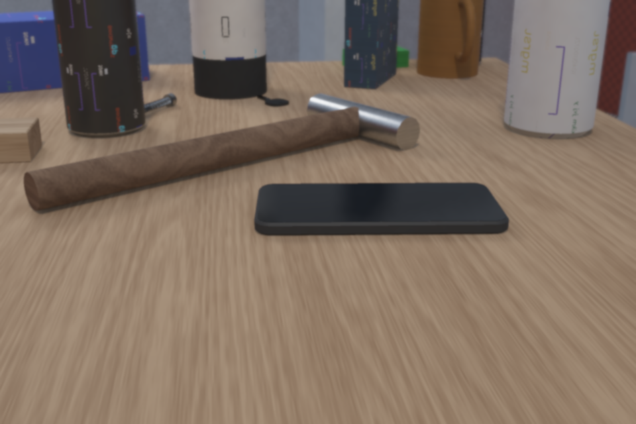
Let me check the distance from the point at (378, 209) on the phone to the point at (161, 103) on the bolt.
34 centimeters
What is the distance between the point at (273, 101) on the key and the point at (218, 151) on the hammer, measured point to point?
22 centimeters
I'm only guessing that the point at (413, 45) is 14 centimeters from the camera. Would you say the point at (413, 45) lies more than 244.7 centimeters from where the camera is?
yes
